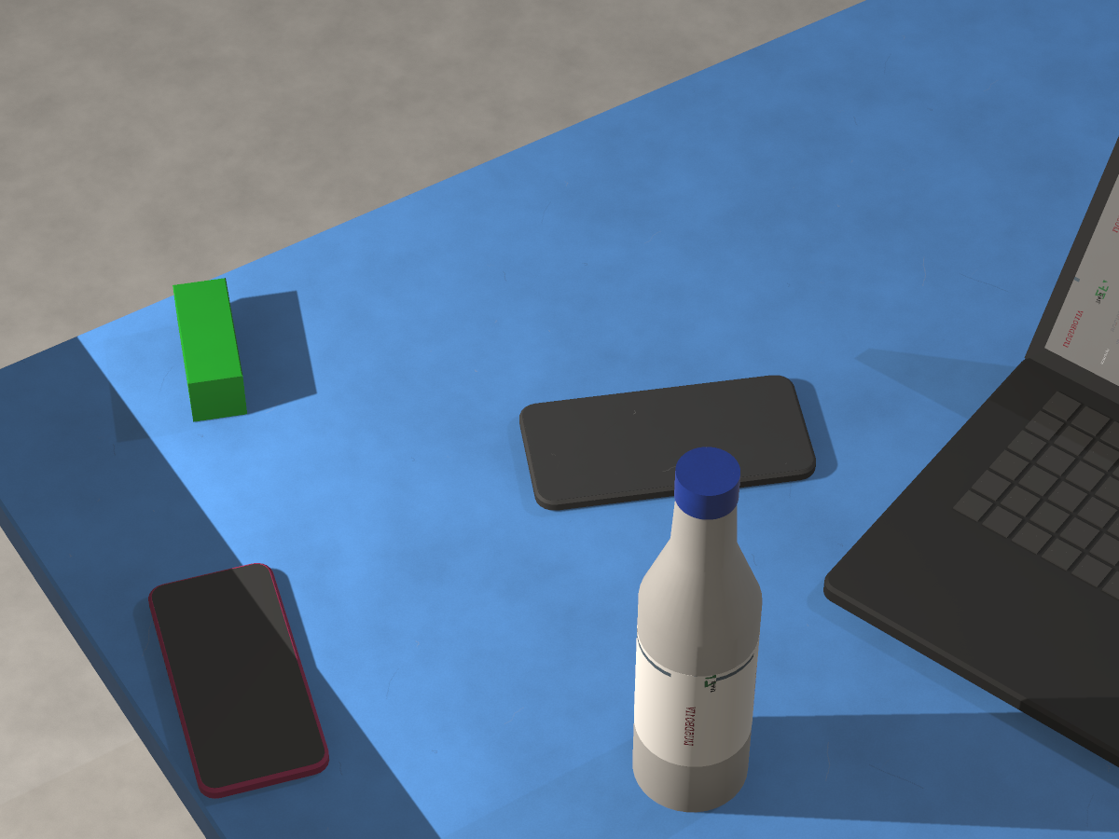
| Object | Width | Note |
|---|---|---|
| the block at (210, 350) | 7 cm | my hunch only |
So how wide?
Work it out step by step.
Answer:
Distance ≈ 165.4 cm
Edge pixels: (183, 353), (236, 345)
Apparent span = √((236 - 183)² + (353 - 345)²) = 54 px
Focal length ≈ 2890 px
True span = distance · apparent span / focal length = 165.4 · 54 / 2890 = 3.1 cm
